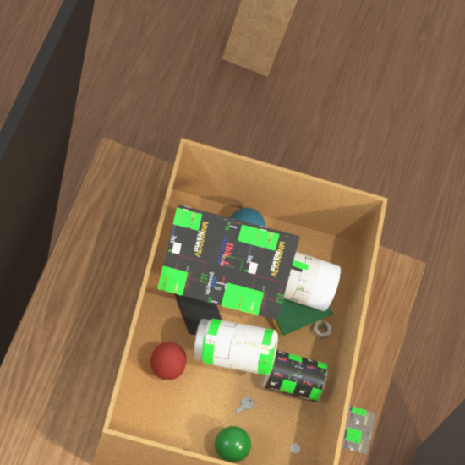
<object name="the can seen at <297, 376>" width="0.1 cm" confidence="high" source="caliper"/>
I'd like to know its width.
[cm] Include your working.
0.1 cm can't be right, so I'll go by the picture.
Depth ≈ 252.1 cm
Endpoints: (272, 369), (325, 384)
Apparent size = √((325 - 272)² + (384 - 369)²) = 55 px
Focal length ≈ 1390 px
Physical size = depth × apparent size / focal length = 252.1 × 55 / 1390 = 10.0 cm
